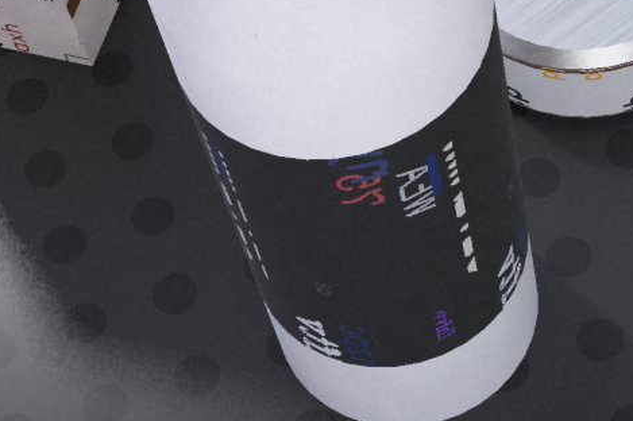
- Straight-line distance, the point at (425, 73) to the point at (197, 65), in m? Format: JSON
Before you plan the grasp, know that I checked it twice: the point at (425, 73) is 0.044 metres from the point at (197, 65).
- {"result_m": 0.044}
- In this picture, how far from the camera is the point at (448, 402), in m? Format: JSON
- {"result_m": 0.552}
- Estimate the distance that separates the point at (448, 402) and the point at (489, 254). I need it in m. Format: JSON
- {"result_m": 0.06}
